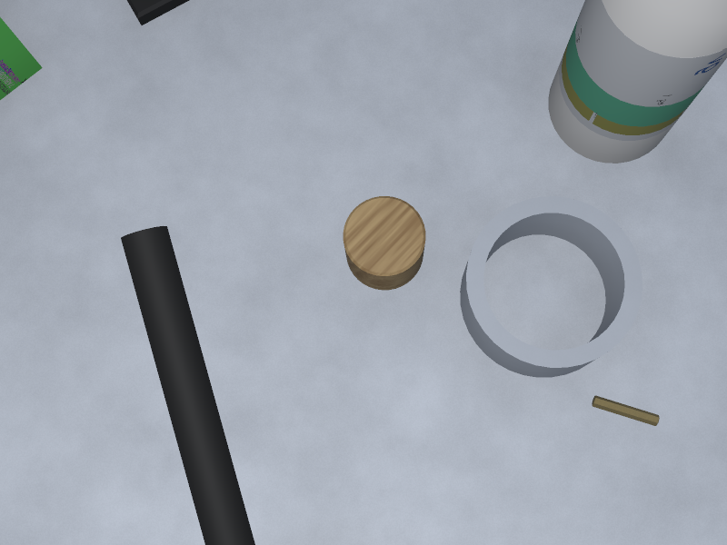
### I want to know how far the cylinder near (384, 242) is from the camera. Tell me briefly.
Estimated at 54.3 centimeters.

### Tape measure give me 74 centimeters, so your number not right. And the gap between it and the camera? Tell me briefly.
74 centimeters, going by the figure you gave.

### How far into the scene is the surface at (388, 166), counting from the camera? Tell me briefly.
Depth: 81.3 centimeters.

